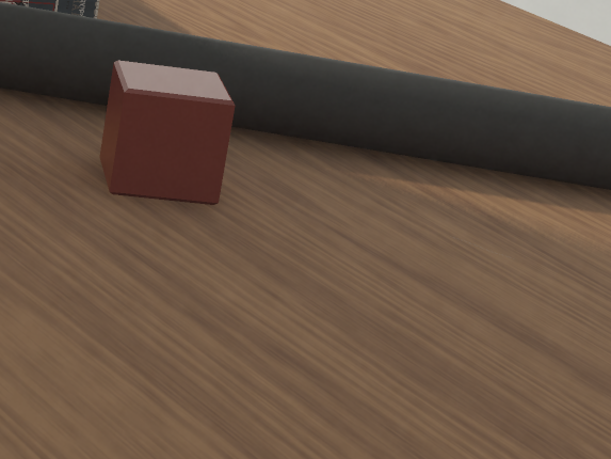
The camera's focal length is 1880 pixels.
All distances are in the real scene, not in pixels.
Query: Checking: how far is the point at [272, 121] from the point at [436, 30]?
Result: 213 millimeters
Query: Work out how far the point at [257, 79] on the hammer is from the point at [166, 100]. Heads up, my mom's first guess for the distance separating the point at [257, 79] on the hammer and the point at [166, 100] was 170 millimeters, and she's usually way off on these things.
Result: 74 millimeters
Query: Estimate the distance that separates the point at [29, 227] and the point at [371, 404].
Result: 109 millimeters
